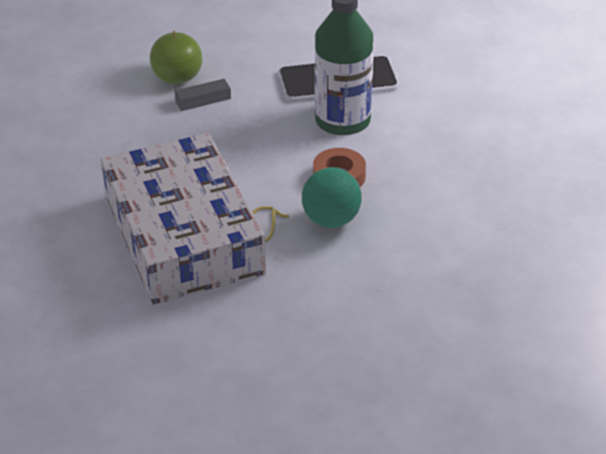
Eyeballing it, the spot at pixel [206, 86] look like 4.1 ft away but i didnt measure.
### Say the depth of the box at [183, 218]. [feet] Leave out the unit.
5

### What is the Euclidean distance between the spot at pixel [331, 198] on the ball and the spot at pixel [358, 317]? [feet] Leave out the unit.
0.5

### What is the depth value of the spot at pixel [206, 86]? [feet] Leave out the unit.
5.8

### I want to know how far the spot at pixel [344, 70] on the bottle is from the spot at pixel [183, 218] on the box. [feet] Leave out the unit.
0.9

